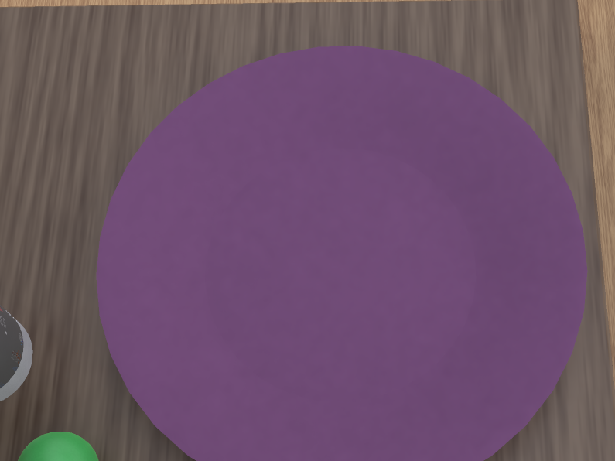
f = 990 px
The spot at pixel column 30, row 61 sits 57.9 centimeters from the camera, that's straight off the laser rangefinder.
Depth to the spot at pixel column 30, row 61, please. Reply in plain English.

Depth: 57.9 centimeters.

